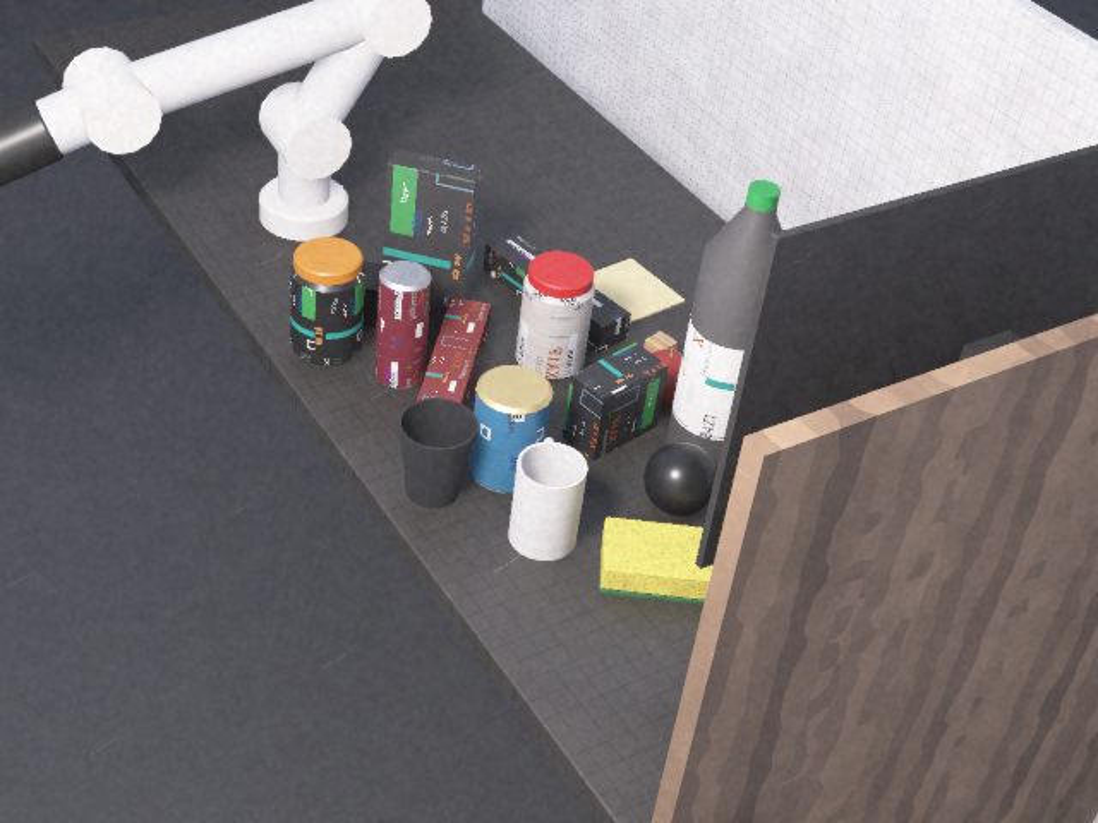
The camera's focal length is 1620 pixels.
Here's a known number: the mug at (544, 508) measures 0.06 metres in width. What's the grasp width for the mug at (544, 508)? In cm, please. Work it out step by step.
Physical span ≈ 6.0 cm (your figure)
There's nothing to calculate: the width is 6.0 cm.
